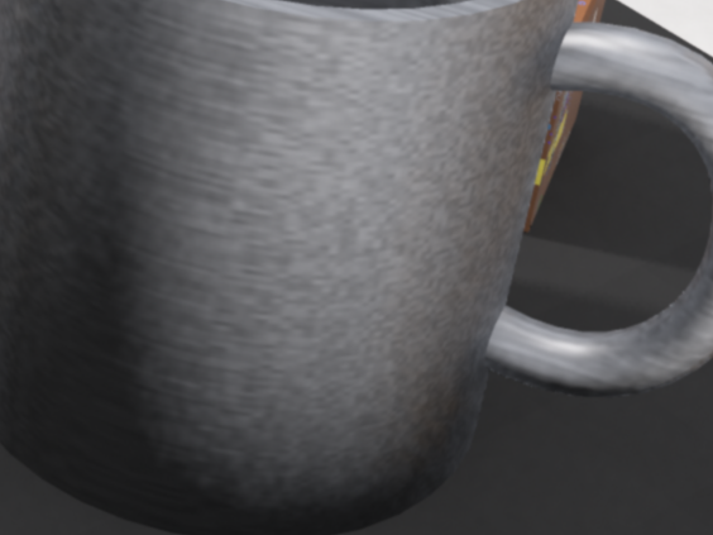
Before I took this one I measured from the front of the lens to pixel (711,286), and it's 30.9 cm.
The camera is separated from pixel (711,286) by 30.9 cm.
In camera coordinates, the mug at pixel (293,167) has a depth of 28.3 cm.
